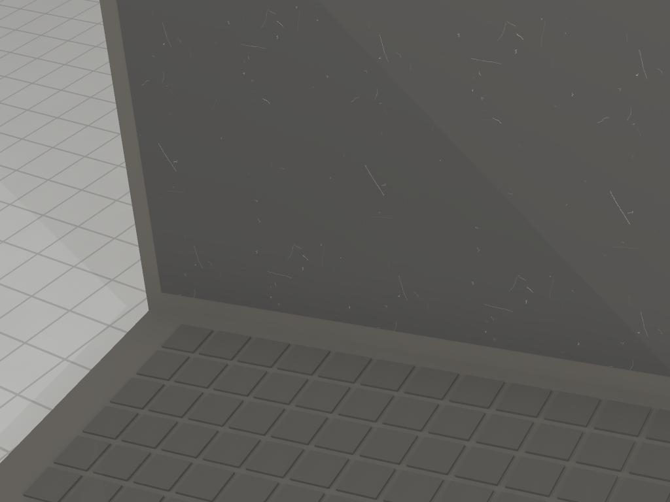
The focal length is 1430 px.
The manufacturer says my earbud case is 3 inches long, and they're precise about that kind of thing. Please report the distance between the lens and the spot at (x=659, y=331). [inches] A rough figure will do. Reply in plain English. The spot at (x=659, y=331) has a depth from the camera of 20 inches.
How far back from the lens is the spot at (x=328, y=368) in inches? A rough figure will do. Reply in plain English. The range from the camera to the spot at (x=328, y=368) is 22 inches.
